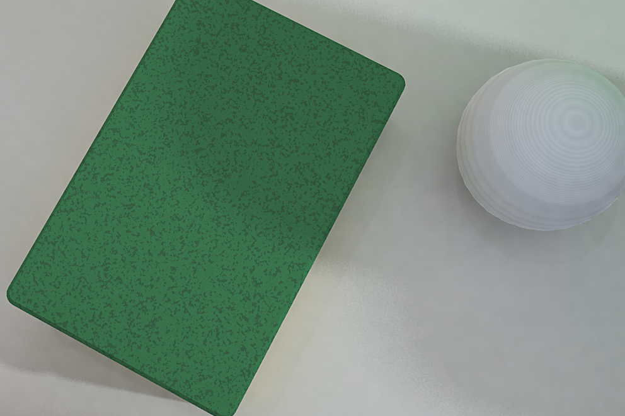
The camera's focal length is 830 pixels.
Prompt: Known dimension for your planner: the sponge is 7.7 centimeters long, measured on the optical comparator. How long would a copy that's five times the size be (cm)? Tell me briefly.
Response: That comes to 38.5 centimeters.

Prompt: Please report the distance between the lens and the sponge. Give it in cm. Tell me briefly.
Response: 16.5 centimeters from the camera.

